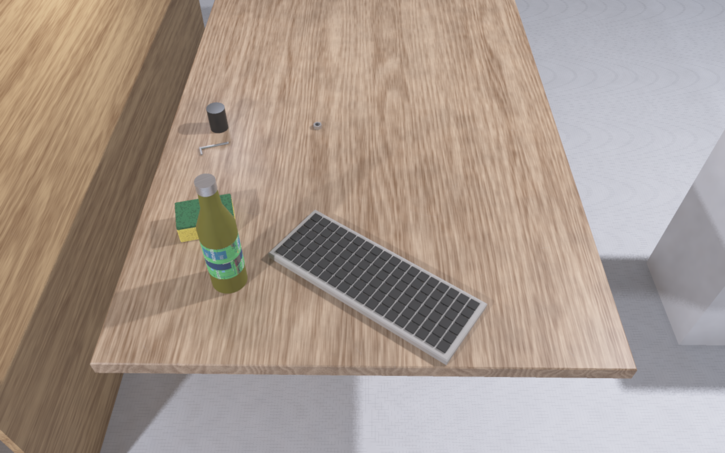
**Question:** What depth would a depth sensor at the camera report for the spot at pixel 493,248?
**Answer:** 107 cm

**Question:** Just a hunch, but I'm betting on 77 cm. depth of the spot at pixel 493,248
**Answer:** 107 cm

